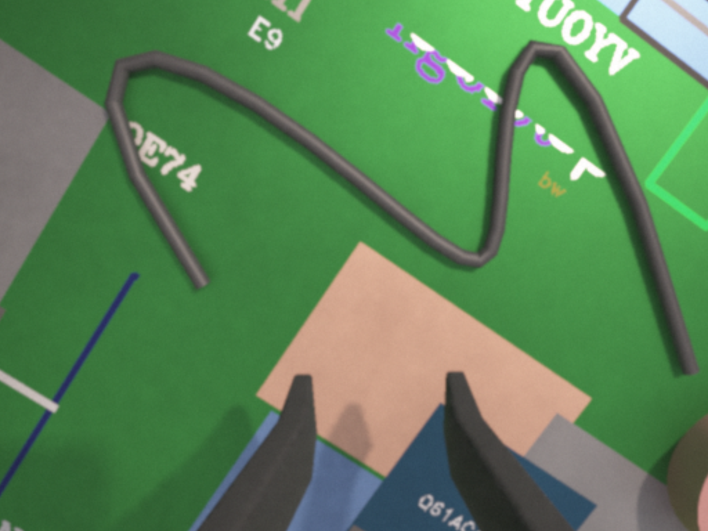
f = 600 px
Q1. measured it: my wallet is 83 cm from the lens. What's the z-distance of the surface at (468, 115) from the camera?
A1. roughly 17.9 cm

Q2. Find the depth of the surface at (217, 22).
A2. roughly 17.7 cm

